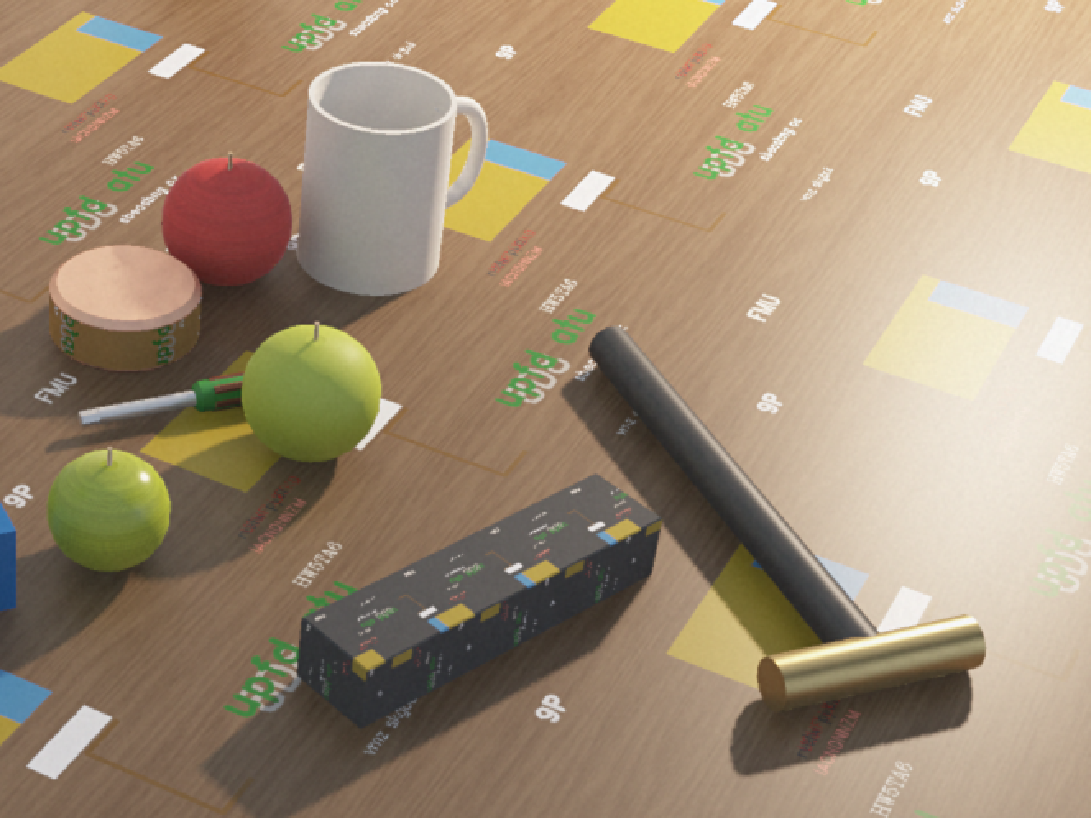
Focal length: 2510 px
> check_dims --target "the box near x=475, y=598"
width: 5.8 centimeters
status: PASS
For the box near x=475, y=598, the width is 5.8 centimeters.
